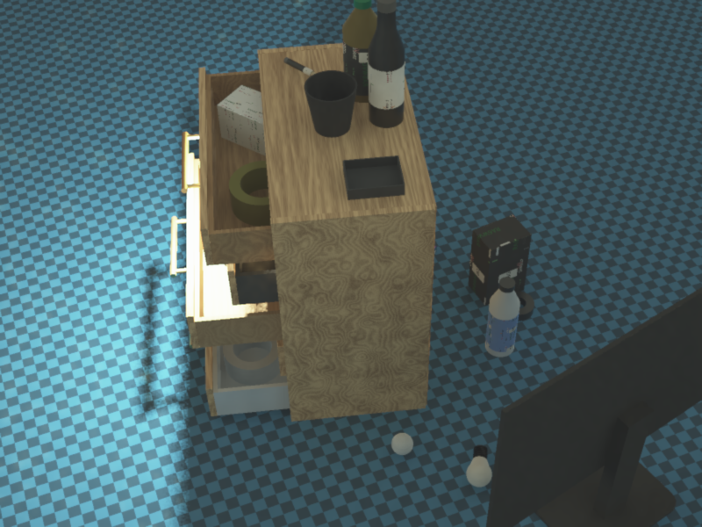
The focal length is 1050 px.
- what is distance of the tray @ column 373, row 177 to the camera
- 5.5 ft
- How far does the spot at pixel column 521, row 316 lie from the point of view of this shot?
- 7 ft
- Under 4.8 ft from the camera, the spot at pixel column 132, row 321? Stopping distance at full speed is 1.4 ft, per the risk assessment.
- nope
